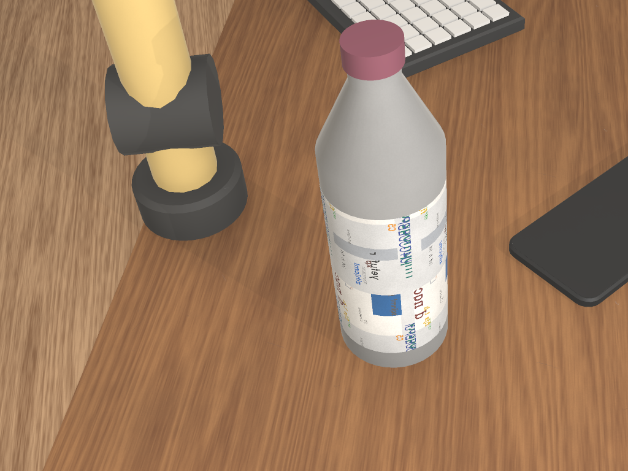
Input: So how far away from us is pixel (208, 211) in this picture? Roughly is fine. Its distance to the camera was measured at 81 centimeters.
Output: 81 centimeters
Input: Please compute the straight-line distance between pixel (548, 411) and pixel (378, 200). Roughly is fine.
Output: 22 centimeters
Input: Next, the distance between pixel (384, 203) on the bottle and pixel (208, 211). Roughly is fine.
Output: 26 centimeters
